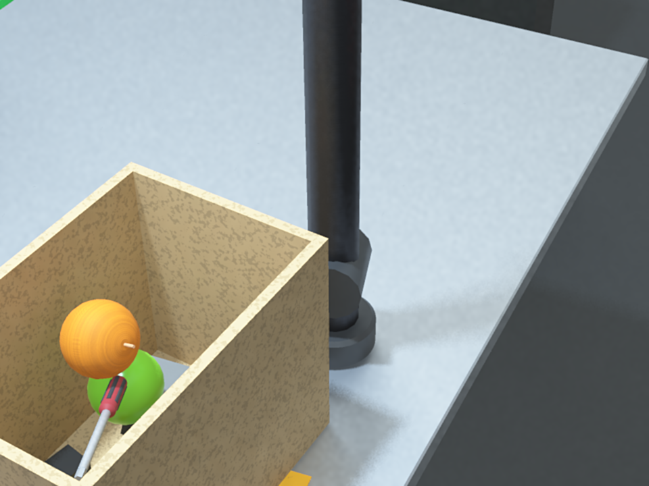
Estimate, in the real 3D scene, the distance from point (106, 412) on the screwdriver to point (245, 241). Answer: 0.186 m
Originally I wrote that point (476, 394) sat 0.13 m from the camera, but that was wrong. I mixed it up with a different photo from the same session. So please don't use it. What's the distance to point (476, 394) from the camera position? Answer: 2.255 m
